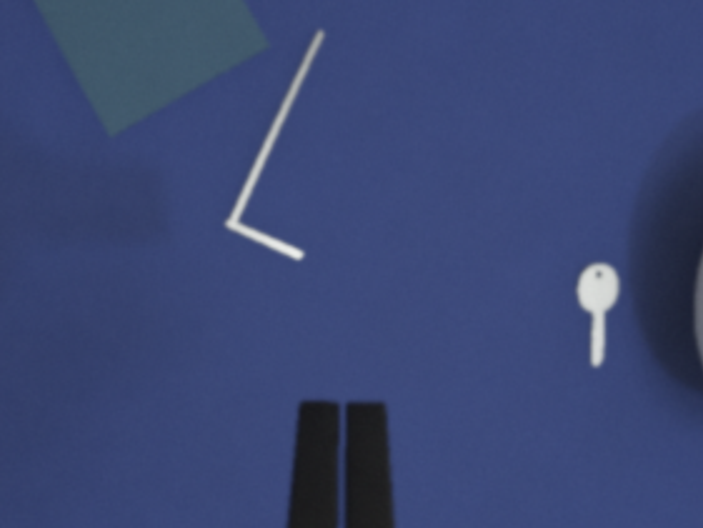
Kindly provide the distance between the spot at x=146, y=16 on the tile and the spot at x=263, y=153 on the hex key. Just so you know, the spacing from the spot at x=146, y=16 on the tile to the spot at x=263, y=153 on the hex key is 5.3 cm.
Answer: 5.3 cm
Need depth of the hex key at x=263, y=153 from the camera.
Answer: about 20.5 cm
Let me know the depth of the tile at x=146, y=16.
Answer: about 19.3 cm
